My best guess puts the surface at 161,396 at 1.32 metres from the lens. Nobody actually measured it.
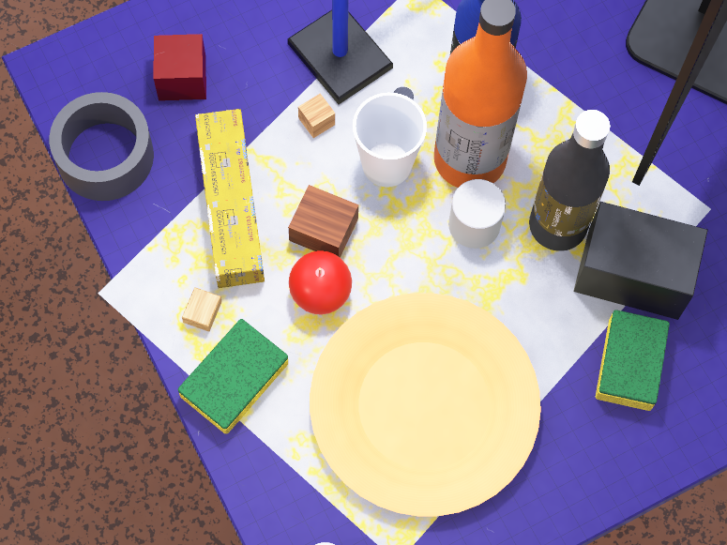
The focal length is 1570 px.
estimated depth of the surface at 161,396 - 2.35 metres
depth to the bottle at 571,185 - 1.45 metres
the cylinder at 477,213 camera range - 1.55 metres
